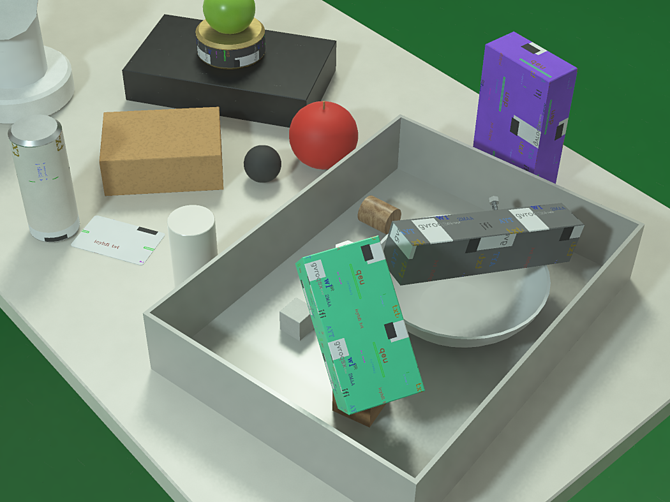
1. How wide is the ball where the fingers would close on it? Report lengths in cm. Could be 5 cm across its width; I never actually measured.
approx. 4 cm
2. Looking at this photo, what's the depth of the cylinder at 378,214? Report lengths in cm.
approx. 116 cm
